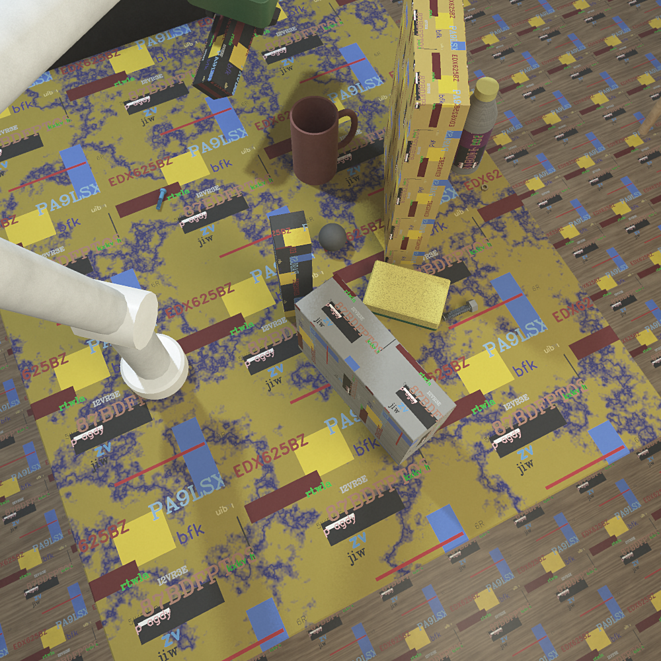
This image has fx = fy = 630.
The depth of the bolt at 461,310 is 34.1 in.
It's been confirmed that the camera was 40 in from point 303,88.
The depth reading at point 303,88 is 40 in.
